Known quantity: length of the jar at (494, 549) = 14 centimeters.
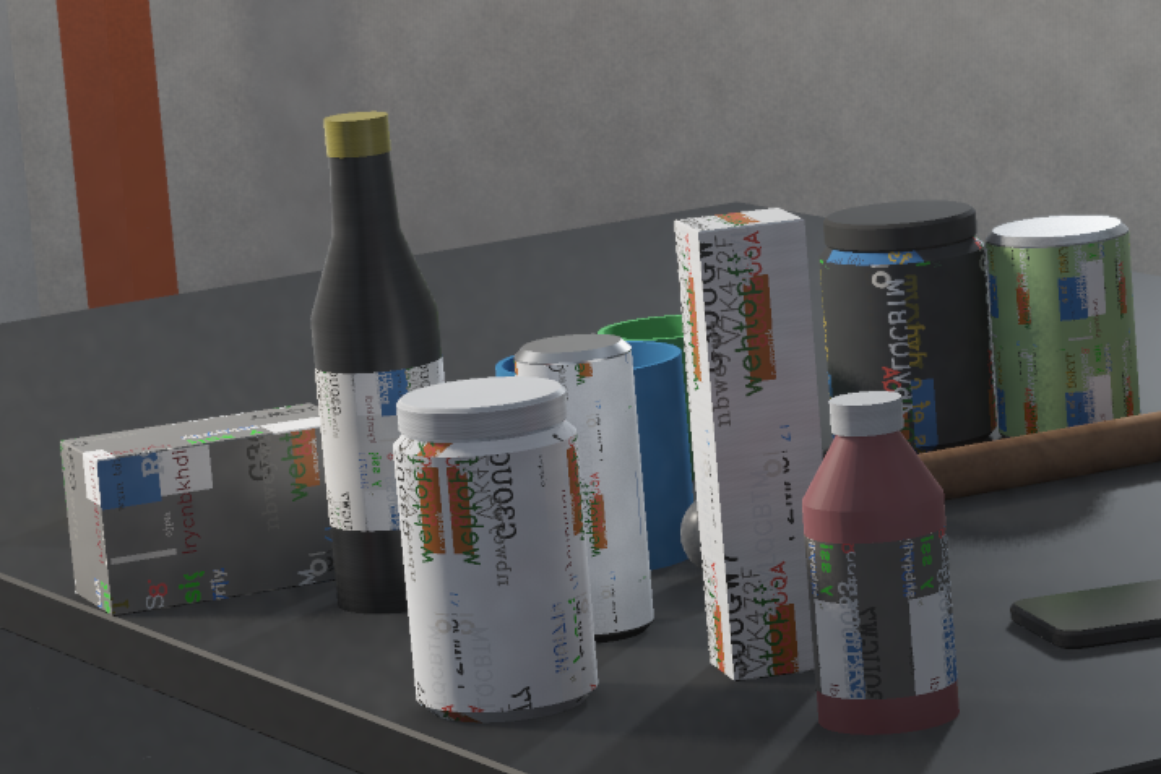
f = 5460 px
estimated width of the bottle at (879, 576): 5 centimeters
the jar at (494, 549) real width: 7 centimeters
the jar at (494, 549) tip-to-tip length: 14 centimeters
